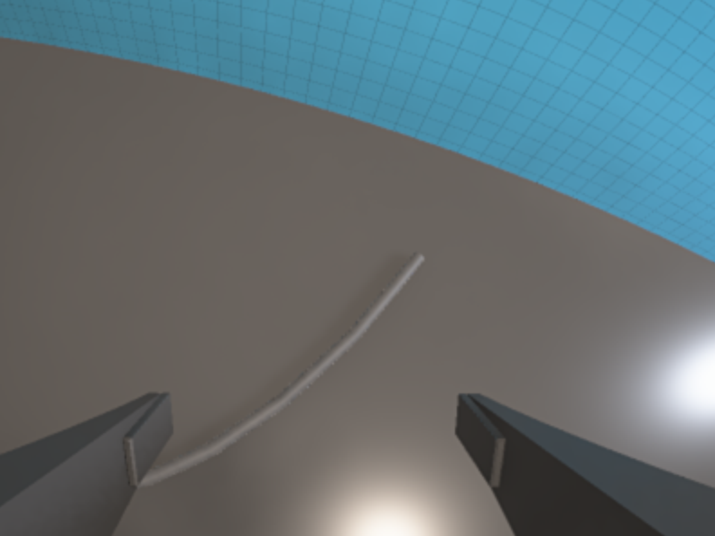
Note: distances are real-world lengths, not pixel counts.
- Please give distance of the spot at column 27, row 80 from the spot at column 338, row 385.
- They're about 28 centimeters apart.
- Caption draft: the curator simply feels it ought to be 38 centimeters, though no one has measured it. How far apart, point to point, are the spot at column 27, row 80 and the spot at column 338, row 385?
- roughly 28 centimeters
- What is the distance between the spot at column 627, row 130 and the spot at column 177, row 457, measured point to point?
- approx 51.9 centimeters
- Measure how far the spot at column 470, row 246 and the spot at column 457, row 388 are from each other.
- They're about 8.2 centimeters apart.
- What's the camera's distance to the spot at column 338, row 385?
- That's 23.7 centimeters.
